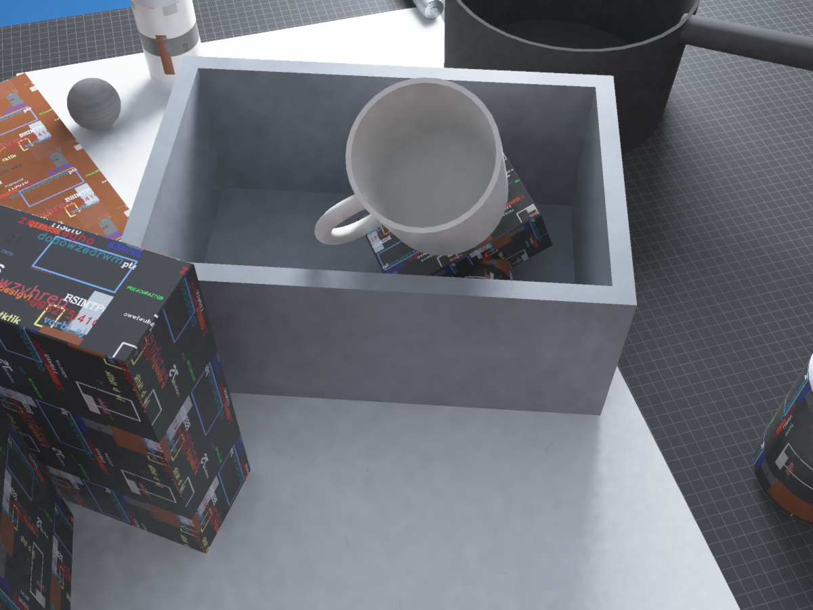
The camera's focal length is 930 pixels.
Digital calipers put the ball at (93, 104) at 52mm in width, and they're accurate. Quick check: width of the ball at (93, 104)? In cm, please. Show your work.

True size ≈ 5.2 cm (given)
No estimate is needed, so the answer is 5.2 cm.
